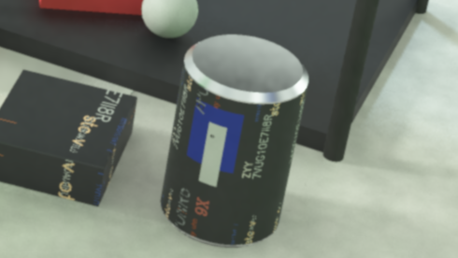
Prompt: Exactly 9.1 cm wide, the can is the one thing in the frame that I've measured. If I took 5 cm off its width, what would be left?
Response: 4.1 cm

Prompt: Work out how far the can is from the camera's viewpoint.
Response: Roughly 125.3 cm

